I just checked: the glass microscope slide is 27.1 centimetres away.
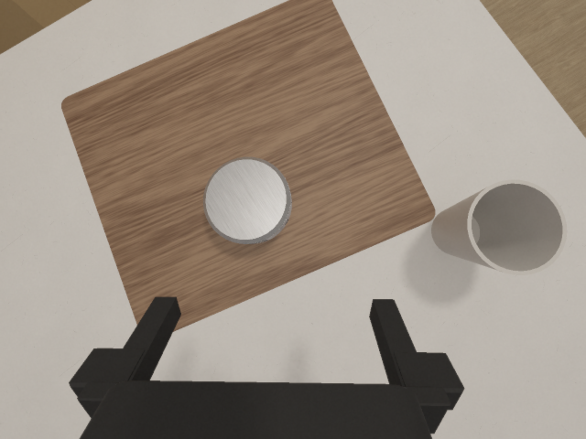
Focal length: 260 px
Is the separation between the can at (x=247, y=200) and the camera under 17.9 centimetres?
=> No
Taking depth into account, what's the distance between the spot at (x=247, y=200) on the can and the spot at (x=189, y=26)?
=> Around 23 centimetres
